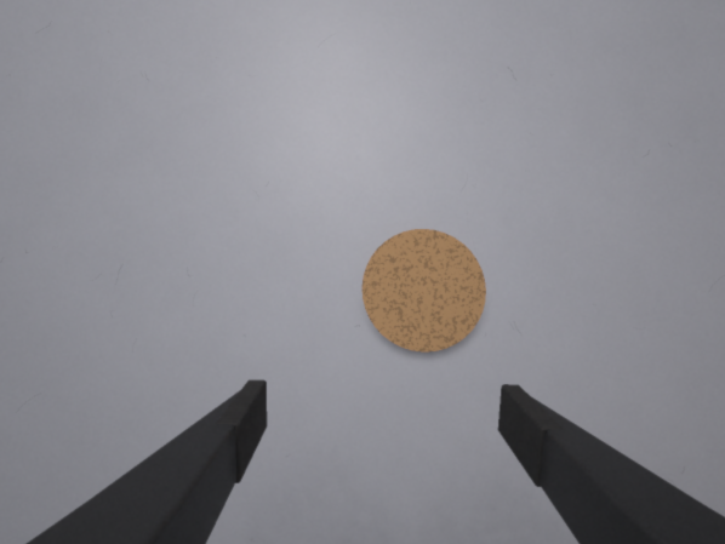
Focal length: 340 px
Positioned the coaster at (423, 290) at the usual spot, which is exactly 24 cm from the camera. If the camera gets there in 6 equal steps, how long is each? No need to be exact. 4 cm
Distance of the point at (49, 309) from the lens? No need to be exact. 25 cm
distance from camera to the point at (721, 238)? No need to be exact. 25 cm
